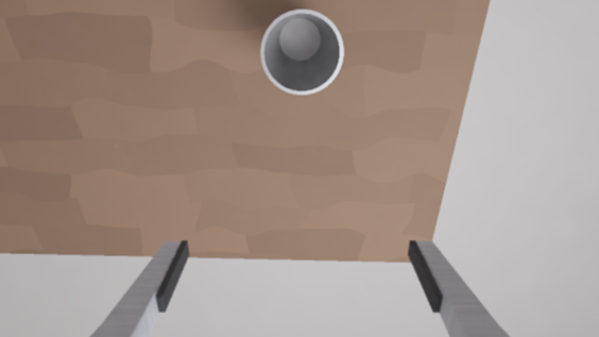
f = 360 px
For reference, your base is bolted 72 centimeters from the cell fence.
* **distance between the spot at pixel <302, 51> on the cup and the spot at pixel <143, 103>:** 20 centimeters
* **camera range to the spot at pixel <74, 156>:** 47 centimeters
